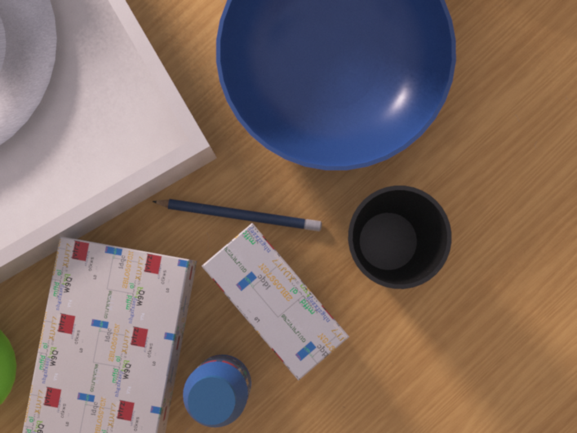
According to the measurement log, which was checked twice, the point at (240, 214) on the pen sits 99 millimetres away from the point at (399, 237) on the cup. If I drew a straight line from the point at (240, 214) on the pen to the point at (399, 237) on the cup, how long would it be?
99 millimetres
